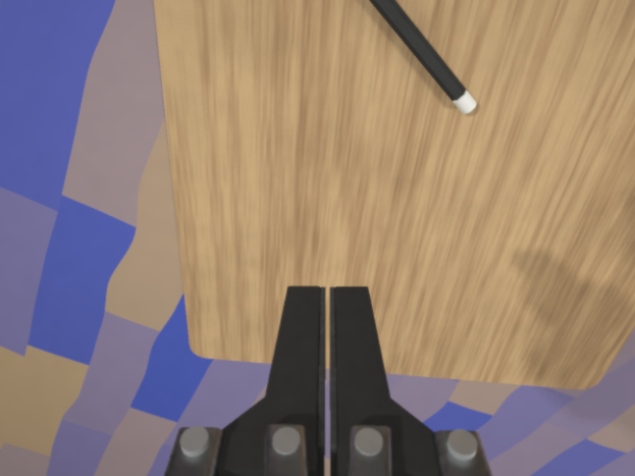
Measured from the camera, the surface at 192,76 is 30.6cm away.
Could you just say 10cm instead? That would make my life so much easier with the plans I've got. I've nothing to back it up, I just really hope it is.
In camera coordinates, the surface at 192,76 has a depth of 30.6cm.
